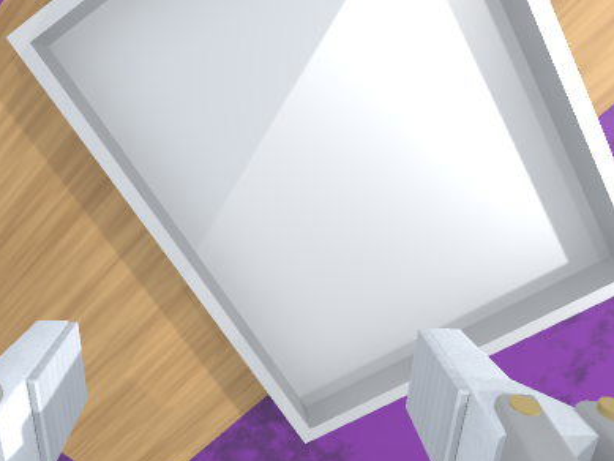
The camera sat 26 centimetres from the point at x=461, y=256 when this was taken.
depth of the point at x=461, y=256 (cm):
26
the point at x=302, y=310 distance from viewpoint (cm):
25.9
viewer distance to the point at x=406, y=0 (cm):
21.4
